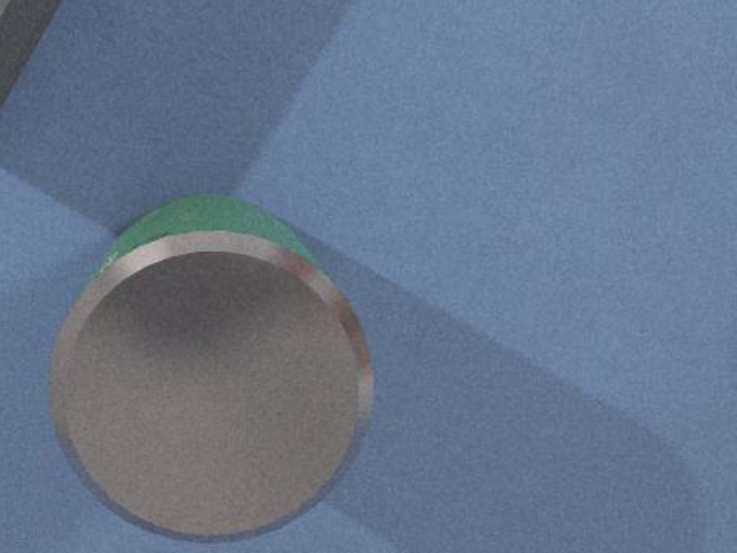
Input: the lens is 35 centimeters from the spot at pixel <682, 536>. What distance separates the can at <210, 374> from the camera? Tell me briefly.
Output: 20 centimeters from the camera.
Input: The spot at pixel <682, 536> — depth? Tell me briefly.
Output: Depth: 35 centimeters.
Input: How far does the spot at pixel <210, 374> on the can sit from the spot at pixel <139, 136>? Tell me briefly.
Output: Straight line: 12 centimeters.
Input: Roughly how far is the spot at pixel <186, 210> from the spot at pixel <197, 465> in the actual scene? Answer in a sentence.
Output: I get 7.5 centimeters.
